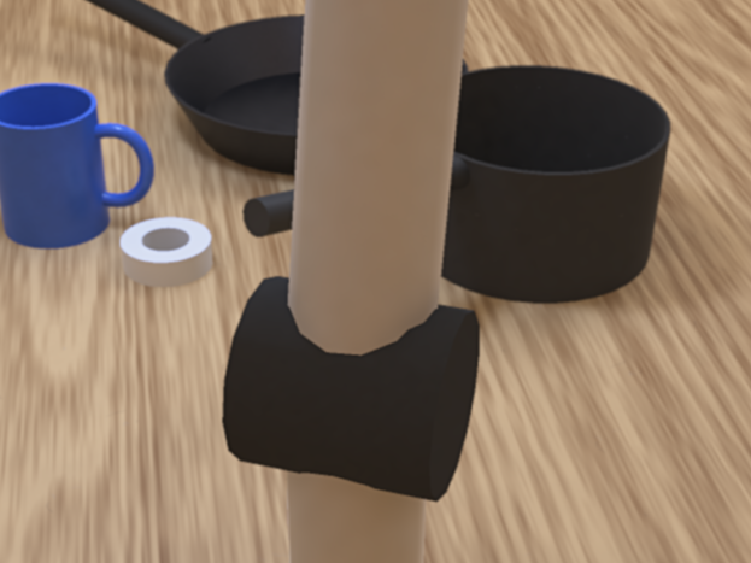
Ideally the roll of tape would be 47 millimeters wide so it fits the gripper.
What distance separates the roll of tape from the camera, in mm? 902 millimeters
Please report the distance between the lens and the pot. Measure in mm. 859 millimeters
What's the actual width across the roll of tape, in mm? 58 millimeters
